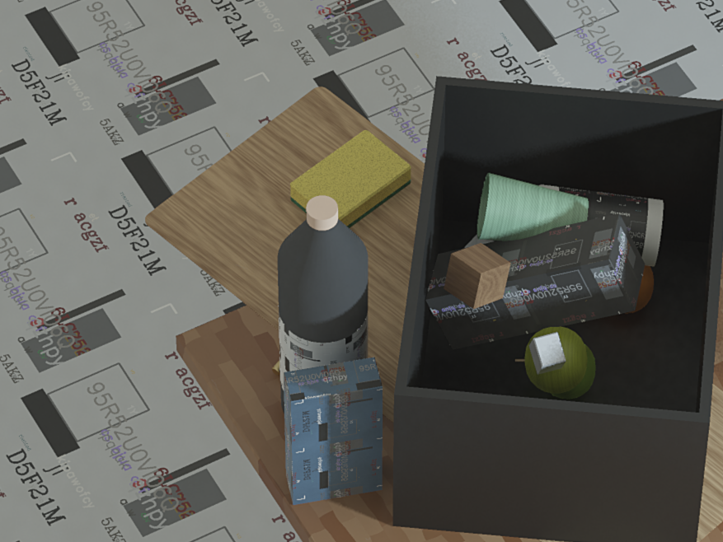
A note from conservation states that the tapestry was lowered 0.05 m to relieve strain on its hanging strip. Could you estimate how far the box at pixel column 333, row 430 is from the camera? About 4.11 m
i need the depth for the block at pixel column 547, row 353 About 4.13 m
